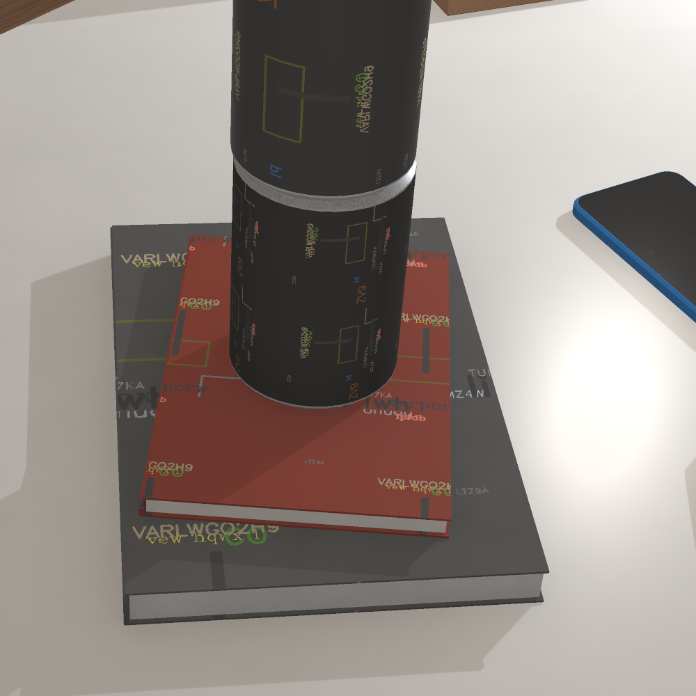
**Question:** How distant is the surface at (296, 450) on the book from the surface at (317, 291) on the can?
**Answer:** approx 2.8 inches

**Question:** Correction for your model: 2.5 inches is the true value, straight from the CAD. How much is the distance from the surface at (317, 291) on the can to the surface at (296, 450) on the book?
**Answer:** No need to estimate: it's 2.5 inches.

